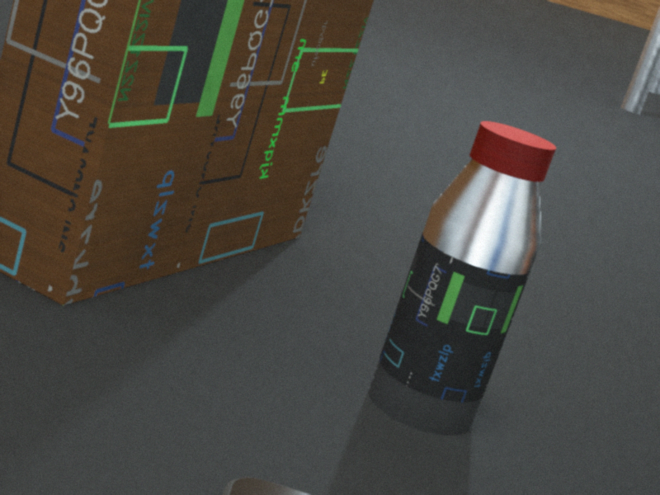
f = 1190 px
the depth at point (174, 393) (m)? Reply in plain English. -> About 0.43 m.
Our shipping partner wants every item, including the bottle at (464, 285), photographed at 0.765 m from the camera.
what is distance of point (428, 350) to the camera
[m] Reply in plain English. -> The depth is 0.454 m.
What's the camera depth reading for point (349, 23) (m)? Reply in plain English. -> I'd estimate 0.595 m.
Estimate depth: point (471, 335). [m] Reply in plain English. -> Somewhere near 0.451 m.
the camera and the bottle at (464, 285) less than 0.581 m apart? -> yes
